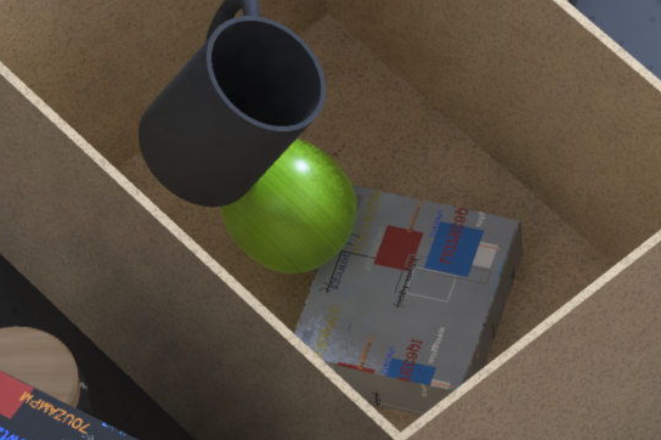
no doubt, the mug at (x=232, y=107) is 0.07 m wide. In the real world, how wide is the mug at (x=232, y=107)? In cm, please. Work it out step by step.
True size = 7.0 cm (given)
No estimate is needed, so the answer is 7.0 cm.
